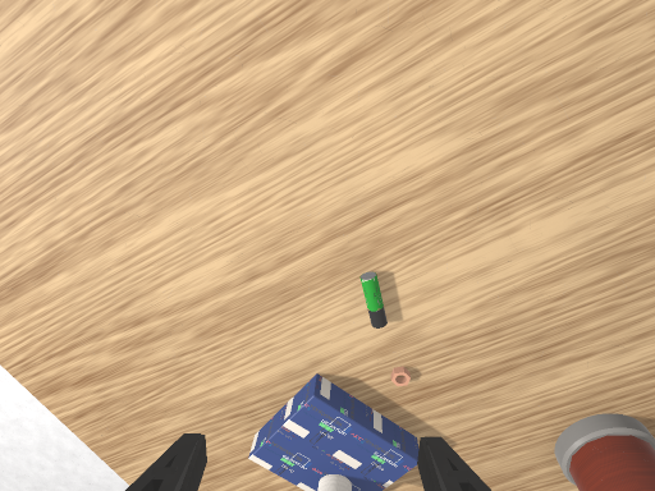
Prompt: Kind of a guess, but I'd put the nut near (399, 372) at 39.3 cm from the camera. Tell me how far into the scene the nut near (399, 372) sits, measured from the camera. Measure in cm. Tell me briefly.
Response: The nut near (399, 372) has a depth from the camera of 39.2 cm.

